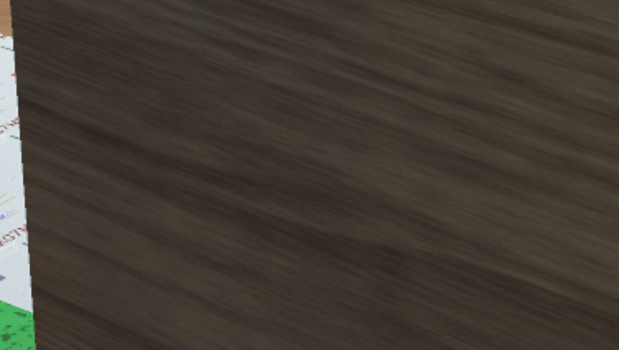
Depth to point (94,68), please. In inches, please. Approximately 27.3 inches.
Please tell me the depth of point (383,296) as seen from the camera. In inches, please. Roughly 25.2 inches.
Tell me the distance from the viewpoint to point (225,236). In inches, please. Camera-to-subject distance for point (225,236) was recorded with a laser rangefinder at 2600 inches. I think there's been a mix-up: it looks like 26.7 inches, not 2600 inches.
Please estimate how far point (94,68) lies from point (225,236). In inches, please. The distance is about 2.7 inches.
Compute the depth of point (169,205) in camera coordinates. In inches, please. 27.2 inches, roughly.
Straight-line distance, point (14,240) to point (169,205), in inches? 11.9 inches
